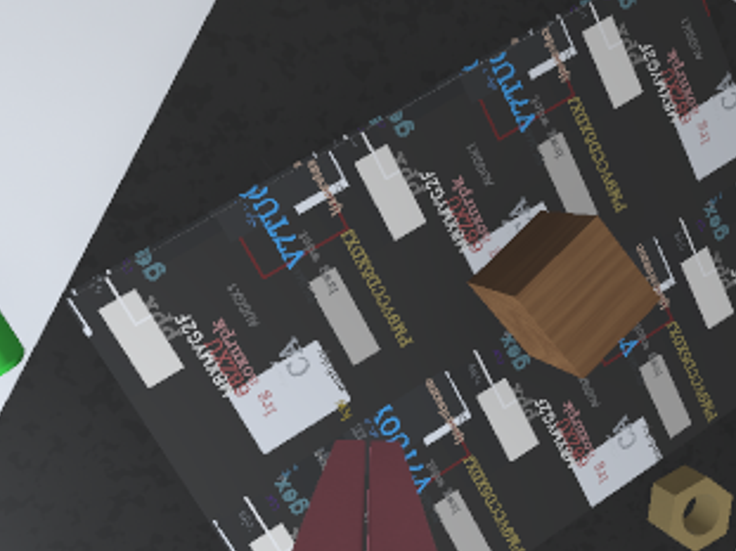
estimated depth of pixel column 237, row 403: 24.8 cm.
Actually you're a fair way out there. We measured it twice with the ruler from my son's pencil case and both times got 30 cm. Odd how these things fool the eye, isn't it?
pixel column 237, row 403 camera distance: 30 cm.
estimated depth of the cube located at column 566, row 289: 28.7 cm.
